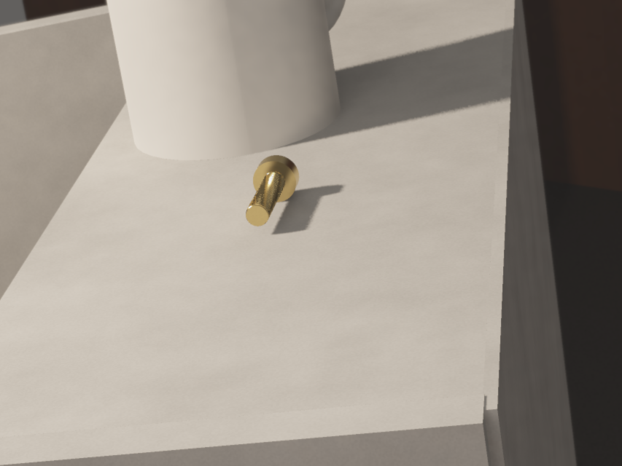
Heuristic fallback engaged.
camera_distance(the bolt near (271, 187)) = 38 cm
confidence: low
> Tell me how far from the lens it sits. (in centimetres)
About 66 cm.
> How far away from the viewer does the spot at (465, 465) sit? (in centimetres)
About 50 cm.
